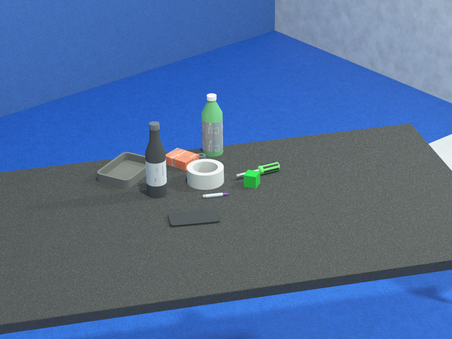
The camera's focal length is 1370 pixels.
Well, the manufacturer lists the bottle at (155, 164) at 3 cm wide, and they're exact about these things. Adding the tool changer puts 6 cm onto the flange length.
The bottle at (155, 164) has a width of 3 cm.
